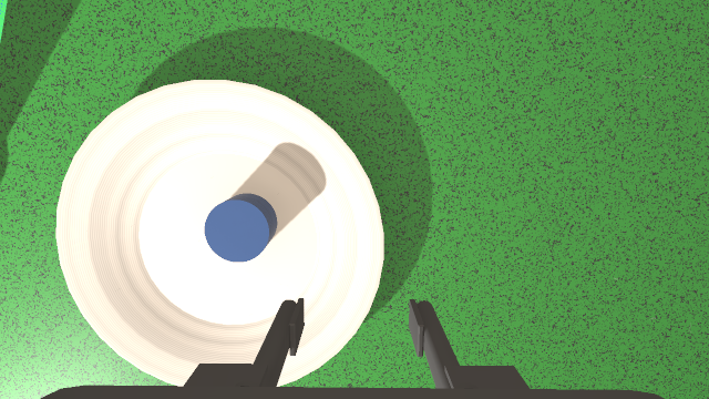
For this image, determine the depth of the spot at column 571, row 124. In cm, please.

28.8 centimeters, roughly.

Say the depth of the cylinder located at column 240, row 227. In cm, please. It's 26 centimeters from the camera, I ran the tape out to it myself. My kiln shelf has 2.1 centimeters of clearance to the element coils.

The depth is 26 centimeters.

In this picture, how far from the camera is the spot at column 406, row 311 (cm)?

30.9 centimeters from the camera.

